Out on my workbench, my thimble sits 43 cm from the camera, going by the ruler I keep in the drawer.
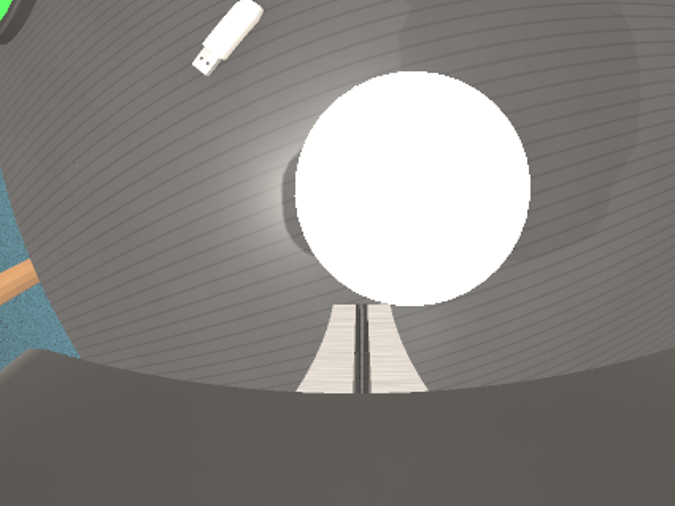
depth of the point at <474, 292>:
18.3 cm
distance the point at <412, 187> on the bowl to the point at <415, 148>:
2 cm
